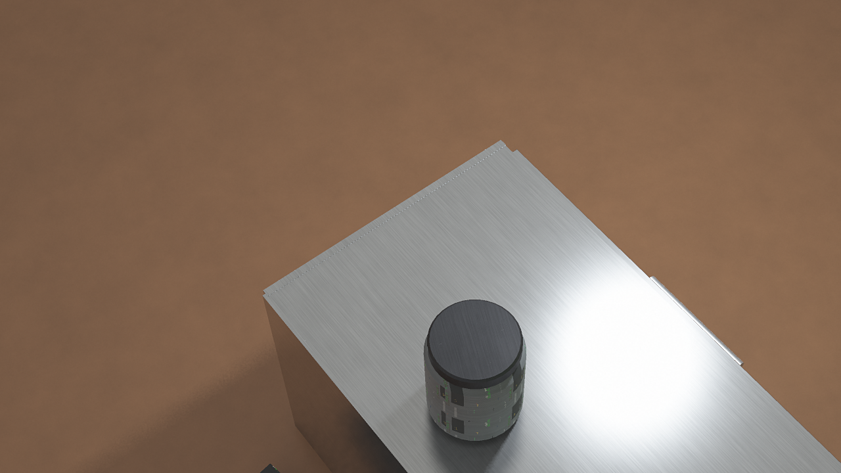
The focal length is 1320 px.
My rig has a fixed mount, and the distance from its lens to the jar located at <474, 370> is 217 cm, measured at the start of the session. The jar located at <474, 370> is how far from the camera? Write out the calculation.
Depth ≈ 217.0 cm (from the question)
Answer: 217.0 cm
